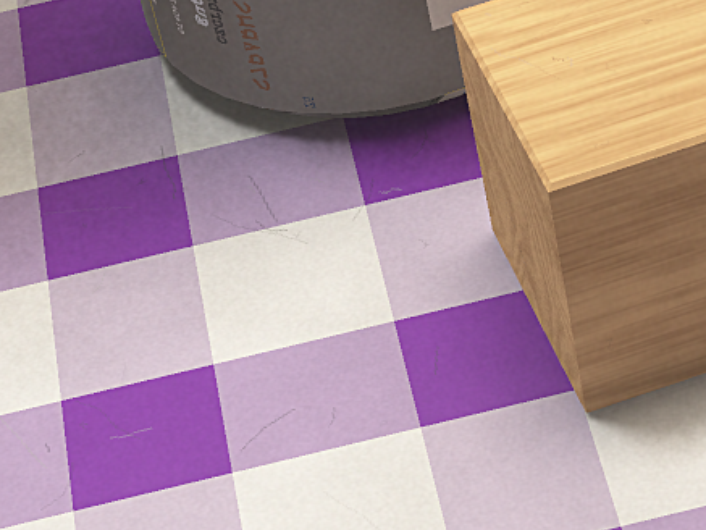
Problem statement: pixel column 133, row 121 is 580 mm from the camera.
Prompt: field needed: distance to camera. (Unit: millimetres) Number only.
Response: 580

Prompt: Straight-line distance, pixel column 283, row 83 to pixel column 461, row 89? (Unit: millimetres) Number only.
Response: 35

